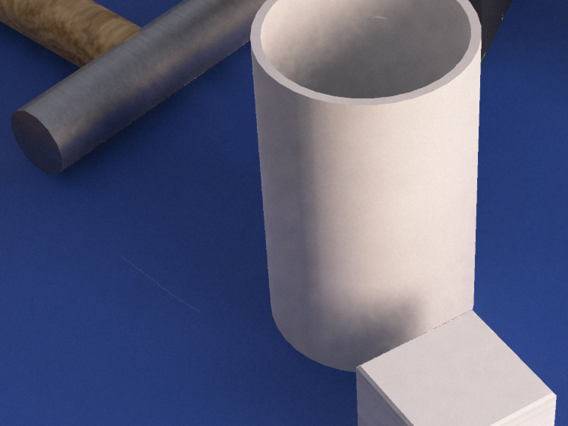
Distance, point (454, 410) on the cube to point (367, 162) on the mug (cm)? Estimated: 7.5 cm.
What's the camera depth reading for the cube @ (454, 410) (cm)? 52.8 cm, roughly.
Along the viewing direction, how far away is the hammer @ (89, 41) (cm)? About 69.5 cm from the camera.
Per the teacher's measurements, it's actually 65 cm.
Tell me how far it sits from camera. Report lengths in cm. The stated value is 65 cm.
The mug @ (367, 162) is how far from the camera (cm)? 50 cm from the camera.
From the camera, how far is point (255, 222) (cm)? 60.8 cm from the camera.
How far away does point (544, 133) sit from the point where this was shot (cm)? That's 63.3 cm.
